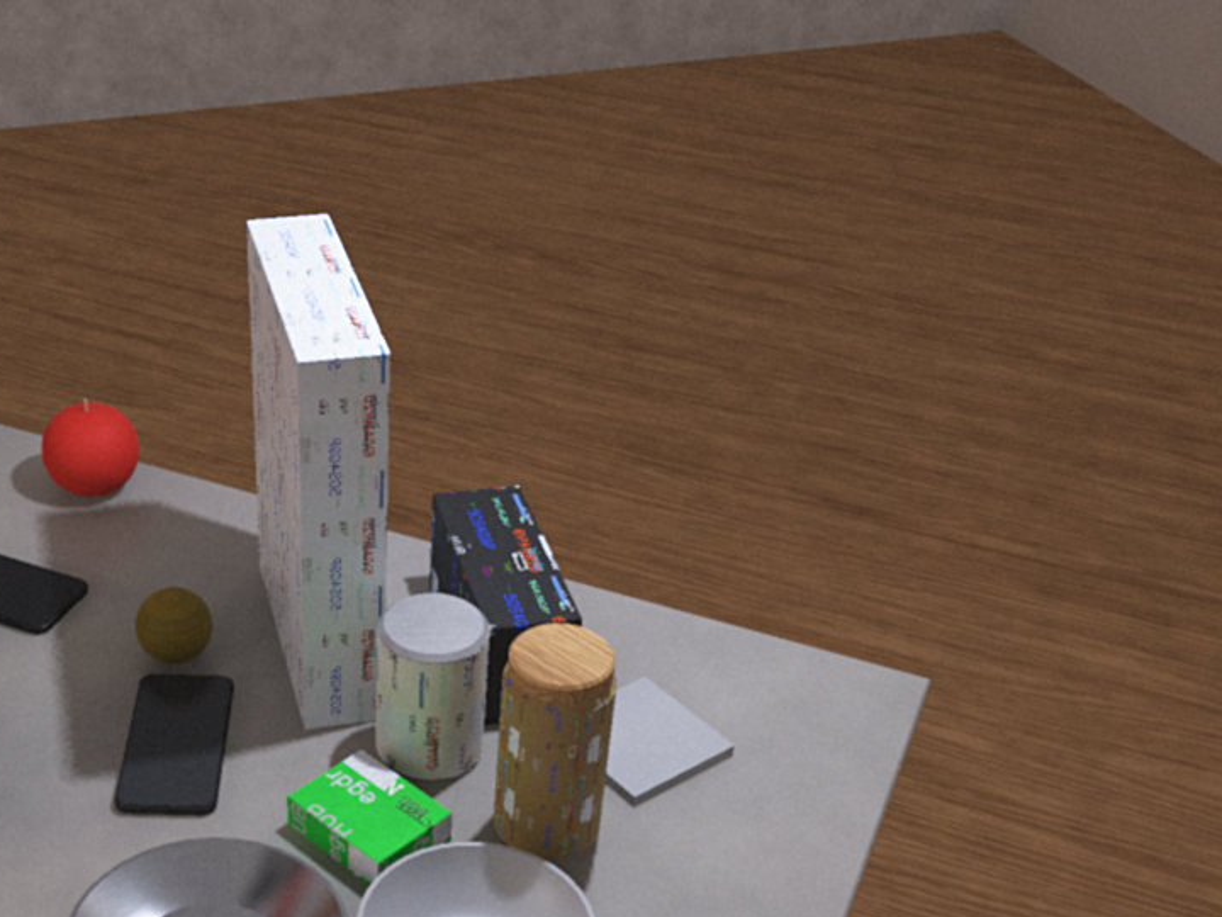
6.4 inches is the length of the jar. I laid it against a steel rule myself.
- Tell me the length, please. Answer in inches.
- 6.4 inches.
